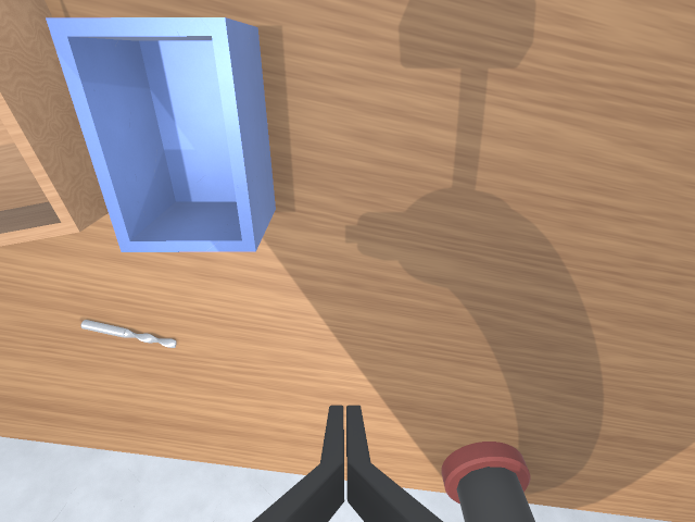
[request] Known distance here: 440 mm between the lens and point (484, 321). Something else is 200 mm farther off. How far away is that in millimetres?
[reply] 640 mm
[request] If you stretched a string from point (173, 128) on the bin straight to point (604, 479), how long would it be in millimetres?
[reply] Around 755 mm
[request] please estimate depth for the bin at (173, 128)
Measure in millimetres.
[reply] Around 334 mm
